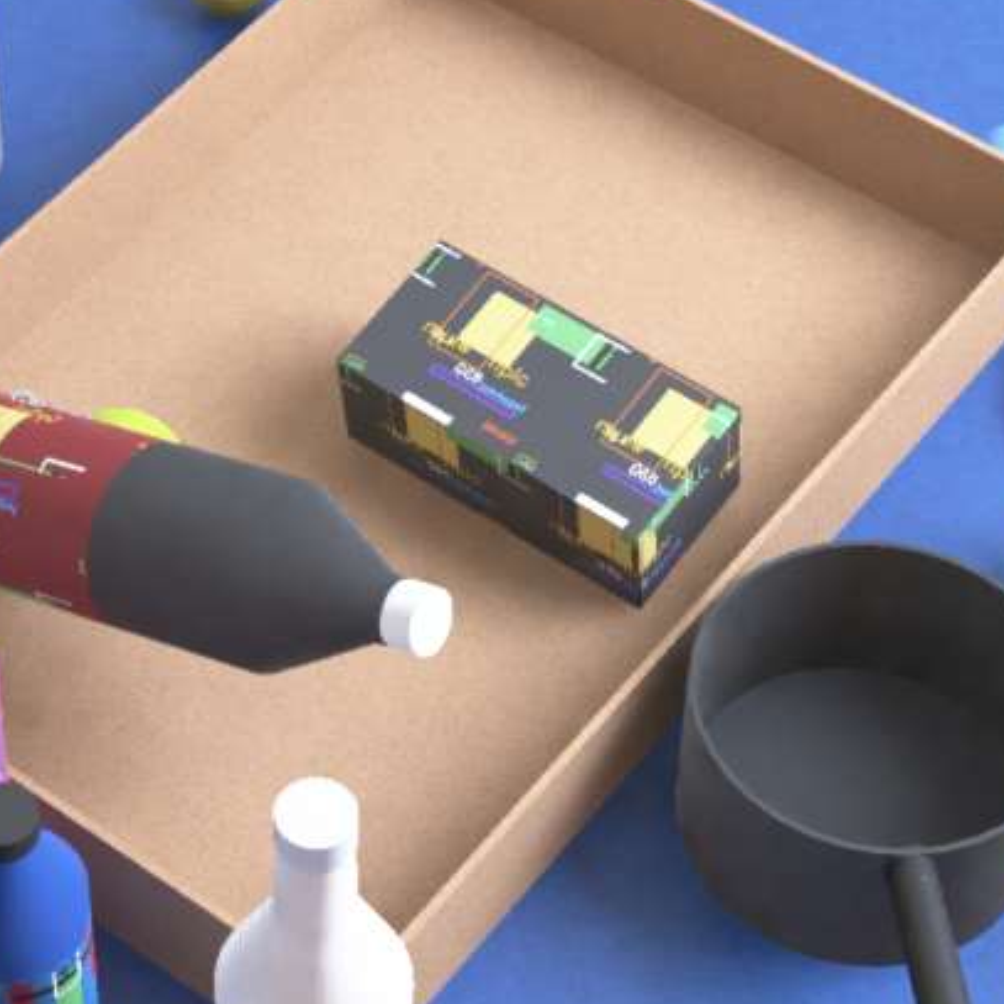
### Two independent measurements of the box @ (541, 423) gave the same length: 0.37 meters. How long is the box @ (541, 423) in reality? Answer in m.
0.37 meters.

